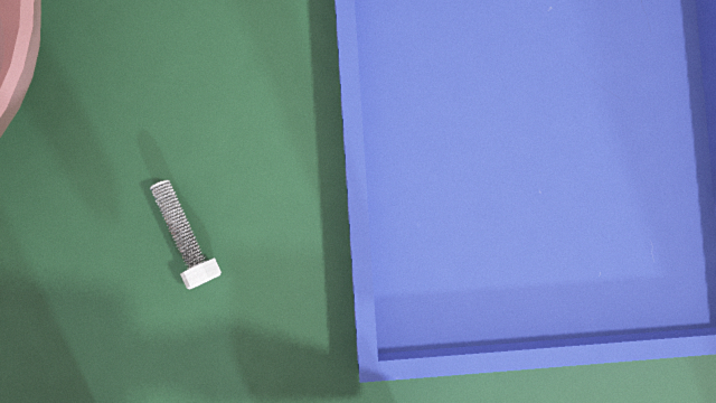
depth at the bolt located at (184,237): 136 mm.
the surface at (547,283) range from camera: 144 mm.
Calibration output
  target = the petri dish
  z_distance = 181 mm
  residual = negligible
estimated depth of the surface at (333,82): 147 mm.
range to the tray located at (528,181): 145 mm.
